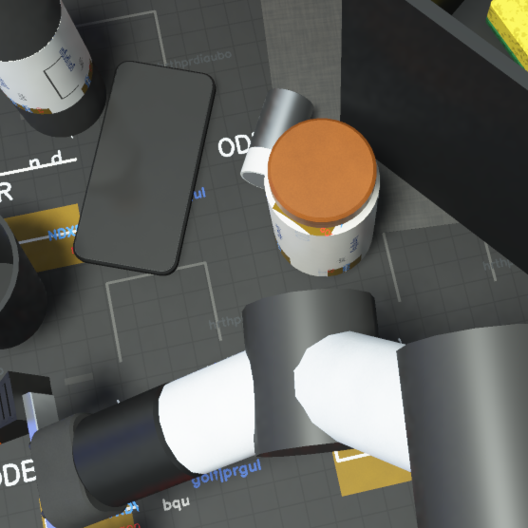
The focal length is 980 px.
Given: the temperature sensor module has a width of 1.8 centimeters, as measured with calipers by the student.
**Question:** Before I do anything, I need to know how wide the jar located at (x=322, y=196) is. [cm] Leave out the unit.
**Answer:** 6.3

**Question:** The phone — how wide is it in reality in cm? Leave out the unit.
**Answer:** 7.1

